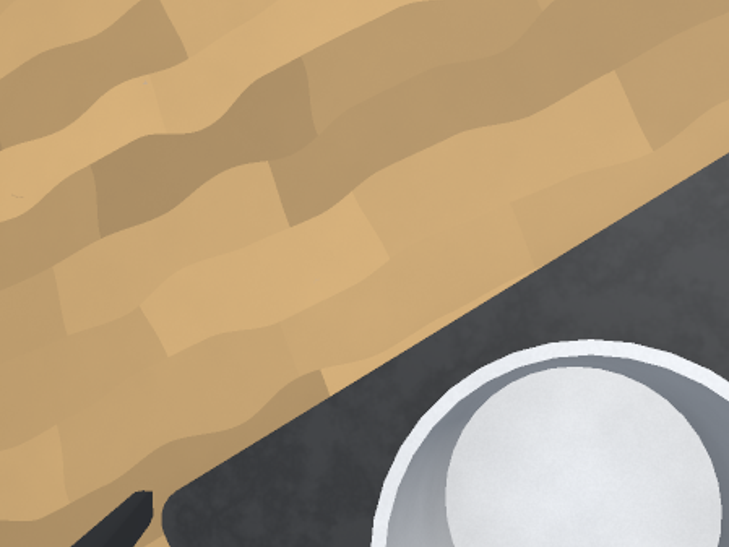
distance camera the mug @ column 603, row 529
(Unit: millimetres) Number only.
197
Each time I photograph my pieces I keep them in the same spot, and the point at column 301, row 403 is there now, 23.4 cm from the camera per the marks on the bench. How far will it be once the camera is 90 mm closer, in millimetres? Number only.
144
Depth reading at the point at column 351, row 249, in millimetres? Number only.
238
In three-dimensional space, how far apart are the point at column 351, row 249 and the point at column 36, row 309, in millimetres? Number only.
124
